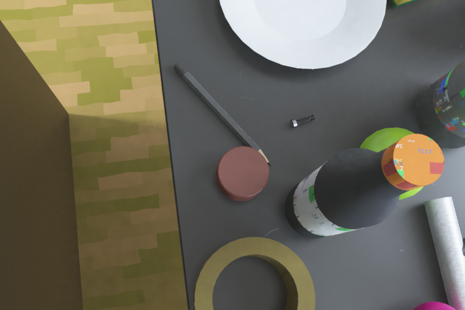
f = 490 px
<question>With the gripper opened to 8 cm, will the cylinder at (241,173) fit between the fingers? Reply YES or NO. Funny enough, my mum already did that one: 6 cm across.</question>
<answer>YES</answer>
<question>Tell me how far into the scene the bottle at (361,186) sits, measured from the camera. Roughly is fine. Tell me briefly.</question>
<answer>37 cm.</answer>
